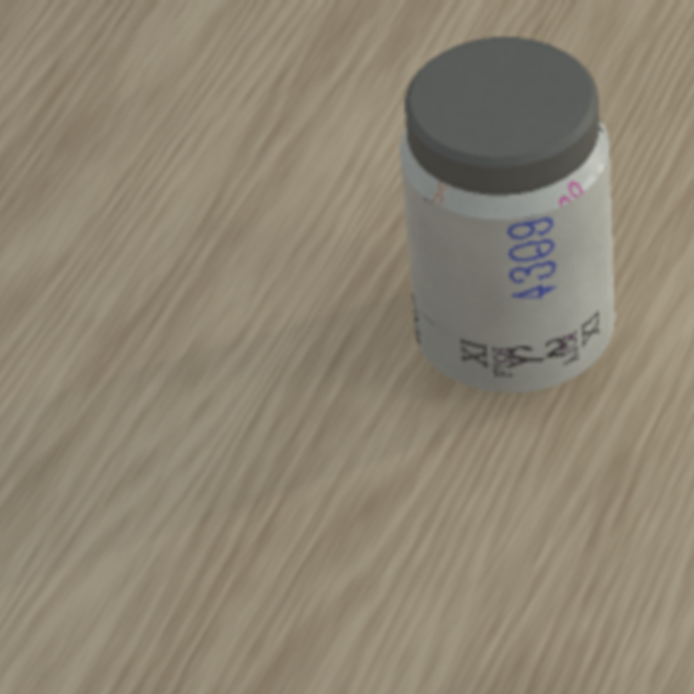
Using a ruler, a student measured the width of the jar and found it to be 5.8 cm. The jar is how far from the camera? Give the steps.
Real size ≈ 5.8 cm (given)
Edge pixels: (408, 220), (610, 208)
Size in pixels = √((610 - 408)² + (220 - 208)²) = 202 px
Focal length ≈ 3960 px
Distance = focal length · real size / size in pixels = 3960 · 5.8 / 202 = 113.7 cm
